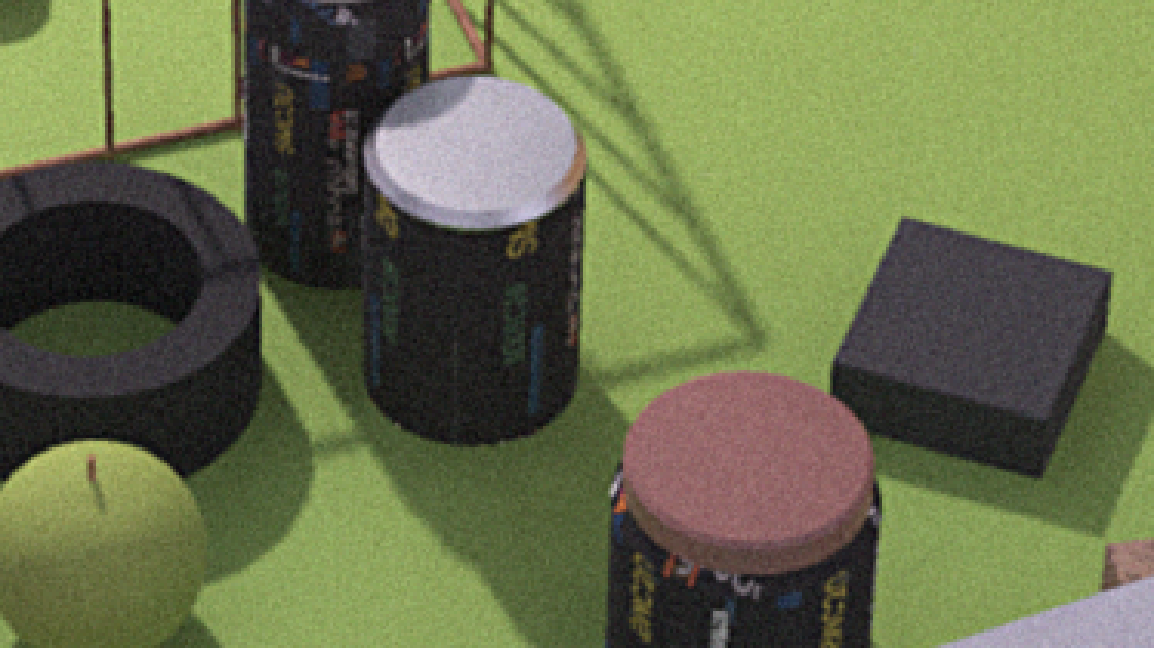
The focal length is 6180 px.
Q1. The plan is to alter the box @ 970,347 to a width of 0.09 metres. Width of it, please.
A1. 0.08 metres.

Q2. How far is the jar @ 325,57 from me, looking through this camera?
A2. 2.07 metres.

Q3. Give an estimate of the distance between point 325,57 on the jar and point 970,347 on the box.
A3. 0.24 metres.

